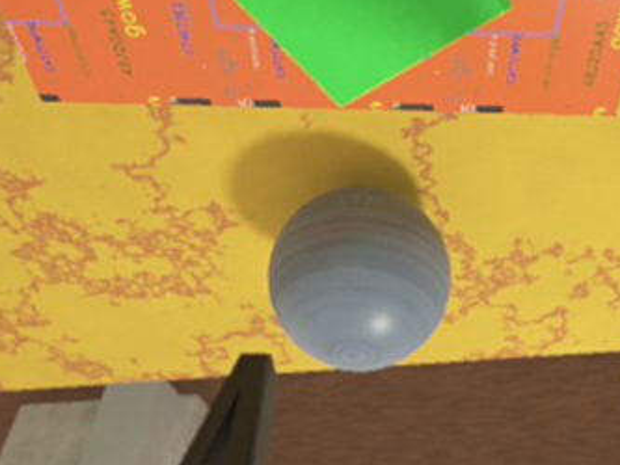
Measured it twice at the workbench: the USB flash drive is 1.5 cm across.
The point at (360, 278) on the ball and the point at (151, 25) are 9.7 cm apart.
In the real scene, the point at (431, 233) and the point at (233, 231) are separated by 9.3 cm, point to point.
